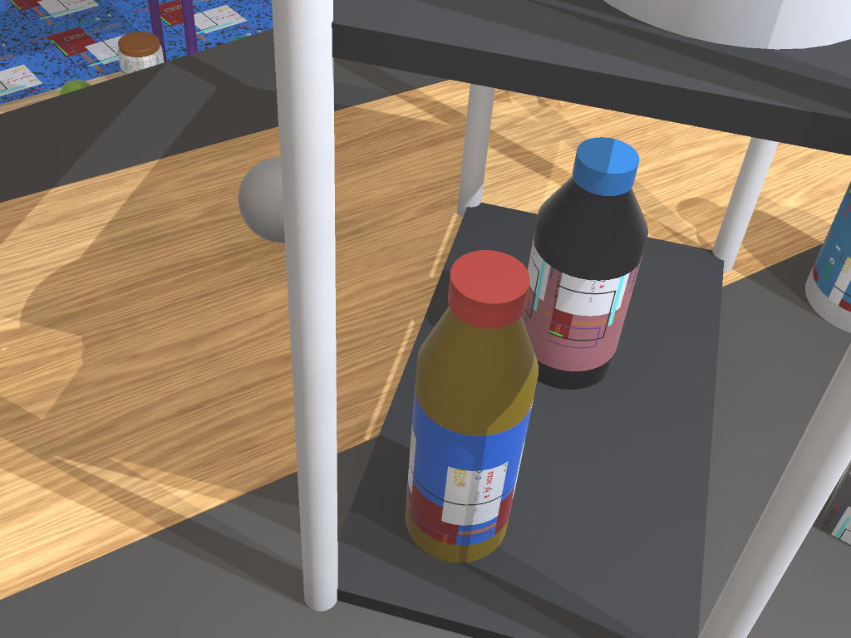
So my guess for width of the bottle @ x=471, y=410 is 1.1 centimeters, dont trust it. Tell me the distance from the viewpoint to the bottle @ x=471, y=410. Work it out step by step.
Actual size ≈ 4.8 cm
Edge pixels: (414, 395), (528, 417)
Size in pixels = sqrt((528 - 414)^2 + (417 - 395)^2) = 116 px
Focal length ≈ 980 px
Distance = focal length * actual size / size in pixels = 980 * 4.8 / 116 = 40.6 cm
